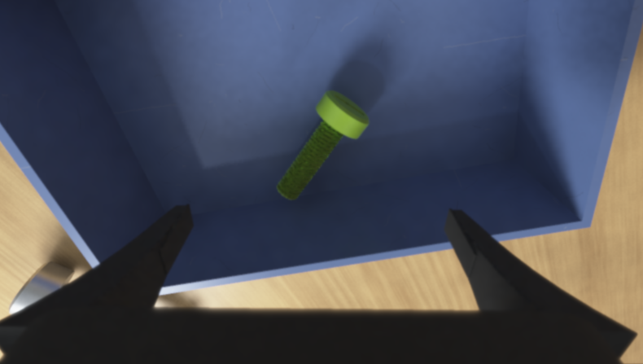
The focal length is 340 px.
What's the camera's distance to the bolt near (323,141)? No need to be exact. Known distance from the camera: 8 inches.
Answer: 8 inches
